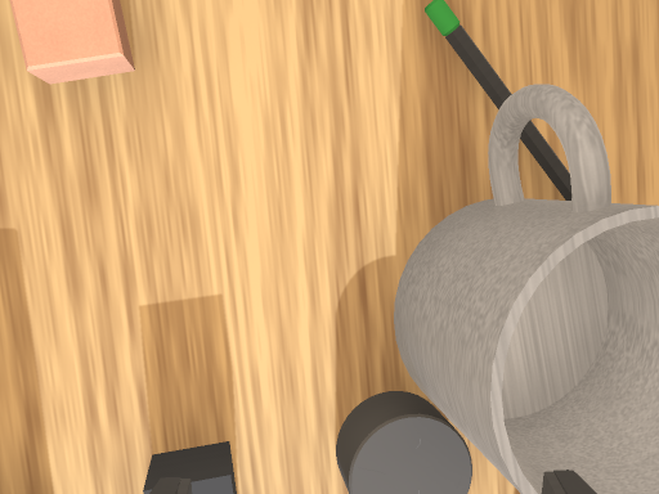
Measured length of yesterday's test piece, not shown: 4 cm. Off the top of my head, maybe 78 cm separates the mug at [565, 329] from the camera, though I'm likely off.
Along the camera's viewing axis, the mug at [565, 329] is 25 cm out.
